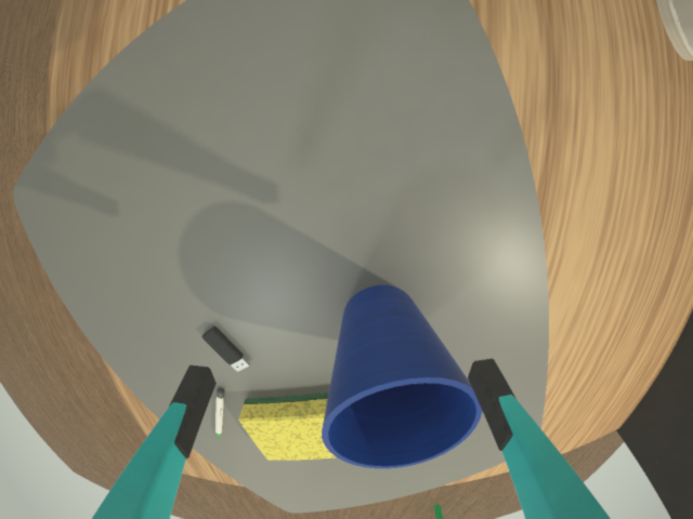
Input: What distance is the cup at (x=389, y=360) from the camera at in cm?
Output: 11.3
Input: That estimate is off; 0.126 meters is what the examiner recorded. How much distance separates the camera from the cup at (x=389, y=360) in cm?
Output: 12.6
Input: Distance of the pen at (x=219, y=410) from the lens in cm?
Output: 26
